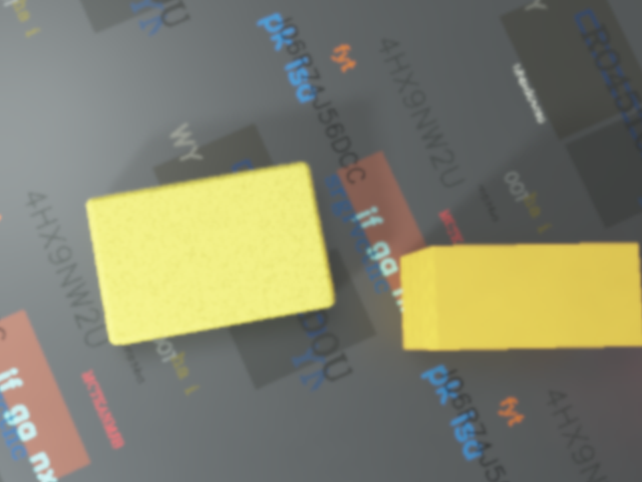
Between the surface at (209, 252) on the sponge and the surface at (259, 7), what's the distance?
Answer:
12.4 cm
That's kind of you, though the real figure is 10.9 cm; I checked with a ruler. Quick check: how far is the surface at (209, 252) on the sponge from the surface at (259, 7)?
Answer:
10.9 cm
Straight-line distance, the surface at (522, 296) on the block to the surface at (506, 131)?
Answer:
8.3 cm
